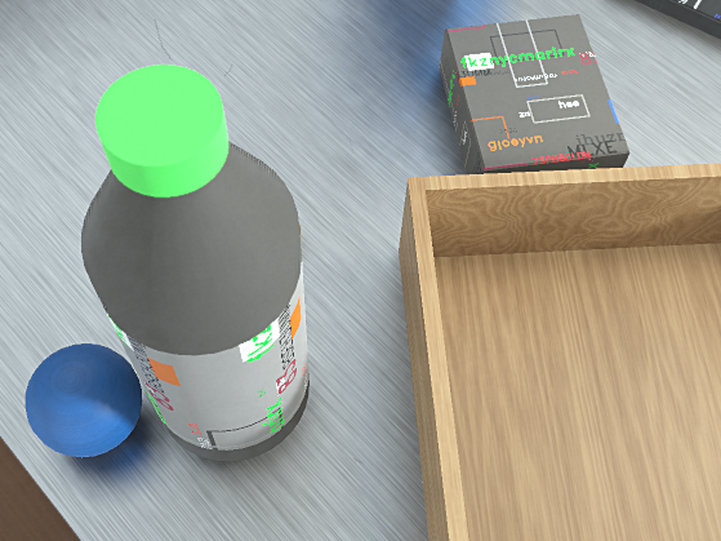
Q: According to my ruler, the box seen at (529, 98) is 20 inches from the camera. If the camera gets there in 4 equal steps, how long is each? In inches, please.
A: 5
